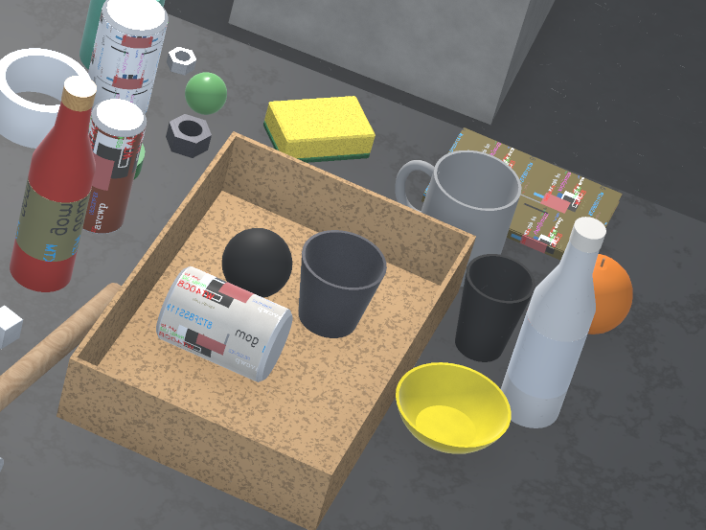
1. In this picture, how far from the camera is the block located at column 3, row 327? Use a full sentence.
The range from the camera to the block located at column 3, row 327 is 336 cm.
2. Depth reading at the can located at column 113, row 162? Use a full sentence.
The depth of the can located at column 113, row 162 is 345 cm.
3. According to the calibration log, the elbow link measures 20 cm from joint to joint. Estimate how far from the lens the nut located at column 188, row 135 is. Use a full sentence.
The z-distance from the camera to the nut located at column 188, row 135 is 365 cm.
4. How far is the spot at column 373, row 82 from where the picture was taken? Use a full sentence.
The distance between the lens and the spot at column 373, row 82 is 486 cm.
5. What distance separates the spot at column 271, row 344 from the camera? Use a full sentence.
The spot at column 271, row 344 sits 336 cm from the camera.
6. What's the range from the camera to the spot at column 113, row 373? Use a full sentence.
Seen from the camera, the spot at column 113, row 373 lies at a depth of 337 cm.
